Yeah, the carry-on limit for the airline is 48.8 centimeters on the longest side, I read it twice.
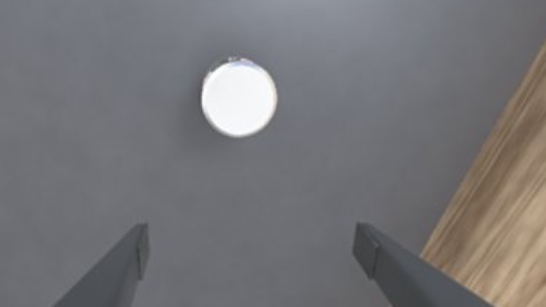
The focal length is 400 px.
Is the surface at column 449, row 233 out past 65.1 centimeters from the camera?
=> Yes.
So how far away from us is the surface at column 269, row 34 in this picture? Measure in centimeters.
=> Roughly 49.5 centimeters.
